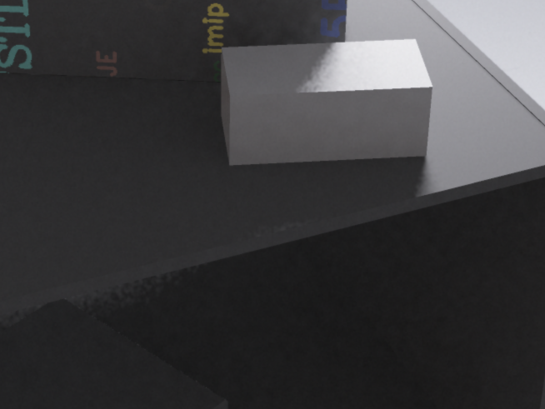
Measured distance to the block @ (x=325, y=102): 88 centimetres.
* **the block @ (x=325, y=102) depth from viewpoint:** 88 centimetres
